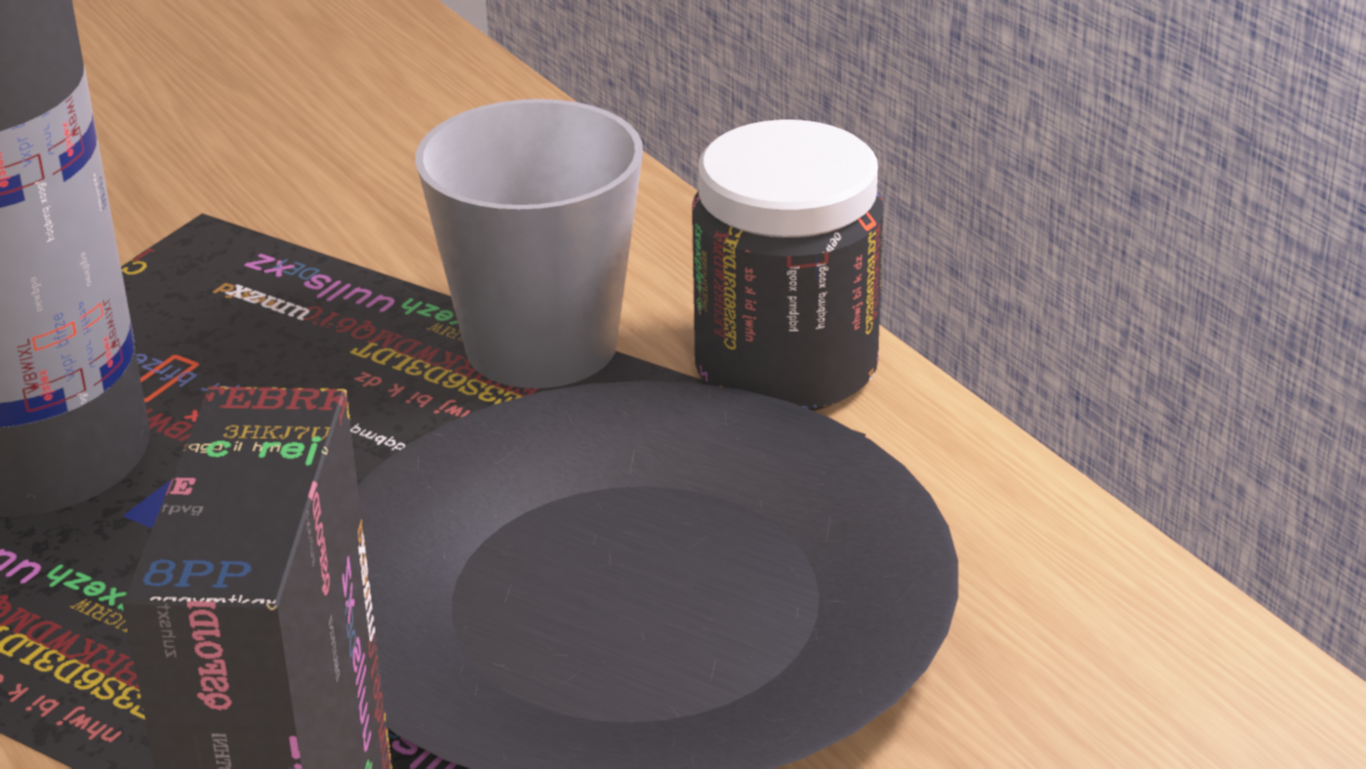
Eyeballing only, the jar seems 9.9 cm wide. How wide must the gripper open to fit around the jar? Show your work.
Distance from the camera ≈ 87.9 cm
Edges: (693, 261), (881, 268)
Size in pixels = √((881 − 693)² + (268 − 261)²) = 188 px
Focal length ≈ 2340 px
Physical size = distance from the camera × size in pixels / focal length = 87.9 × 188 / 2340 = 7.1 cm
